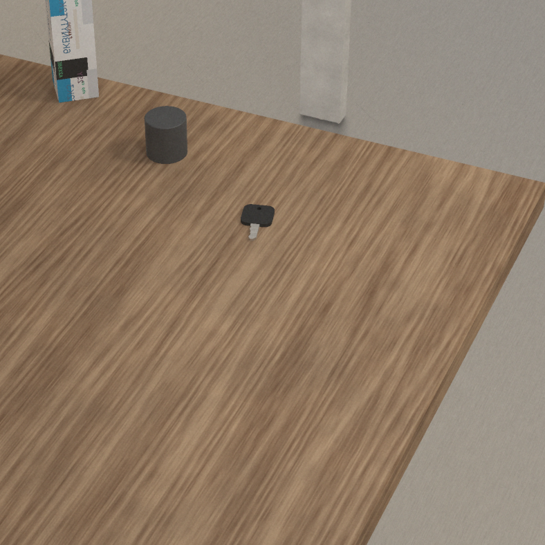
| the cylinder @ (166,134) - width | 0.04 meters |
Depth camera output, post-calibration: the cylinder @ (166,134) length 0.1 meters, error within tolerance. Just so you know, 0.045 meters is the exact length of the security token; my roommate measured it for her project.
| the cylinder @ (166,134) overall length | 0.1 meters |
